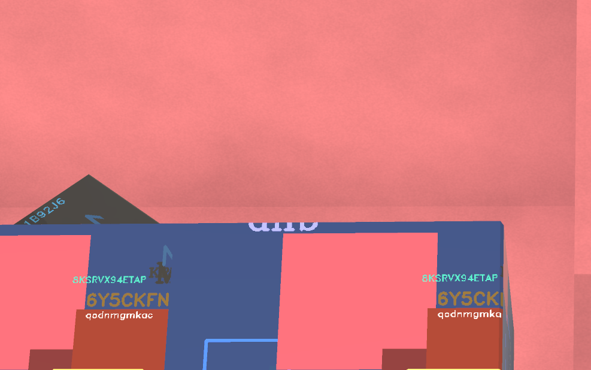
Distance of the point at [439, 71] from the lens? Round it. 0.83 m
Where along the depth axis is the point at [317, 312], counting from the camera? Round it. 0.64 m
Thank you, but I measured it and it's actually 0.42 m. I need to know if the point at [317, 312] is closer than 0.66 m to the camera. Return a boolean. true
